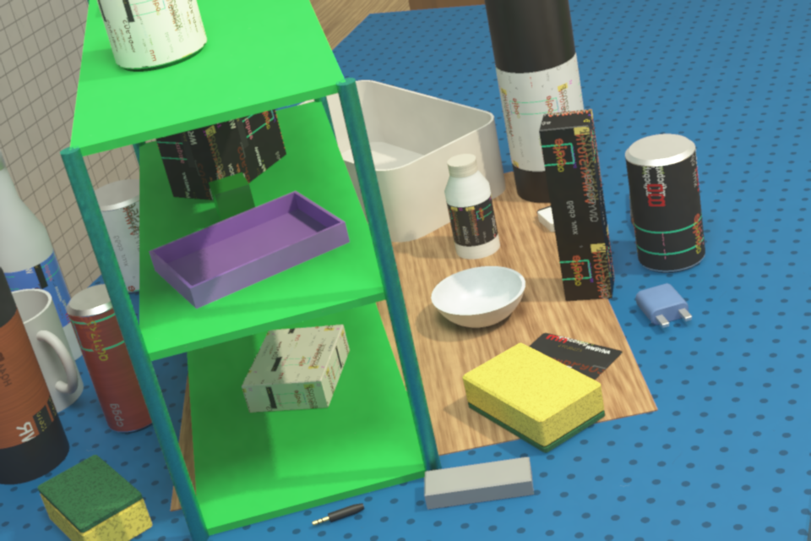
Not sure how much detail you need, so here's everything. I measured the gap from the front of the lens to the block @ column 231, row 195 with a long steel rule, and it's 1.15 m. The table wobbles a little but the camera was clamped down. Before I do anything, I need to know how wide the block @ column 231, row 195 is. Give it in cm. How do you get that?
Distance ≈ 115.0 cm, as given
Edges: (214, 202), (250, 191)
Size in the image = √((250 - 214)² + (202 - 191)²) = 38 px
Focal length ≈ 1320 px
Physical size = distance · size in the image / focal length = 115.0 · 38 / 1320 = 3.3 cm
